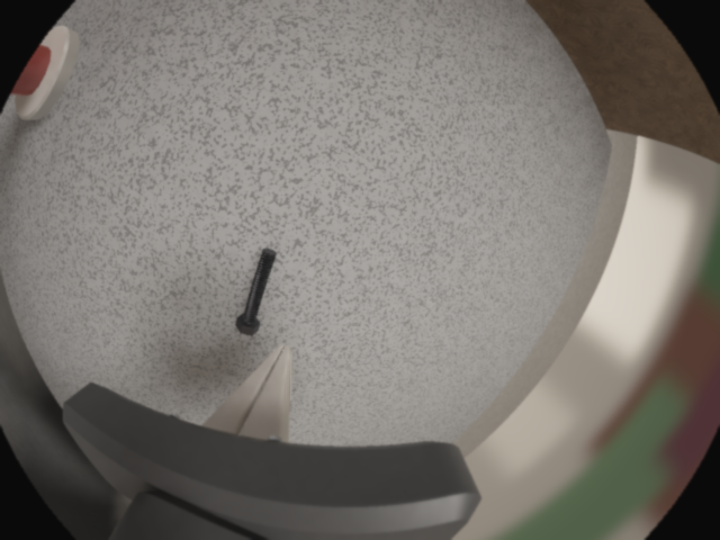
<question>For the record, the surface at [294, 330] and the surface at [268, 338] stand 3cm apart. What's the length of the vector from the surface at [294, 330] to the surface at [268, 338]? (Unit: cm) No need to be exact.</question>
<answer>3cm</answer>
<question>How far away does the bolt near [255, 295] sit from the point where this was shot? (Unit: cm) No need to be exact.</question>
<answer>~20cm</answer>
